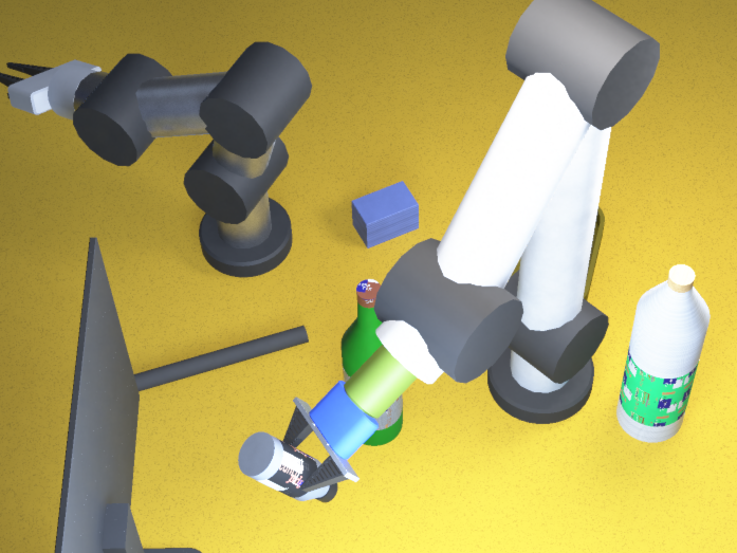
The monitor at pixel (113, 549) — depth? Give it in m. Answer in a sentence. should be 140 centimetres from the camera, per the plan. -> Measured from the camera, the monitor at pixel (113, 549) is 1.67 meters away.
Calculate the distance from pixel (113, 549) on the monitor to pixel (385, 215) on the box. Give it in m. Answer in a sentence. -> Measured point to point, pixel (113, 549) on the monitor and pixel (385, 215) on the box are 0.74 meters apart.
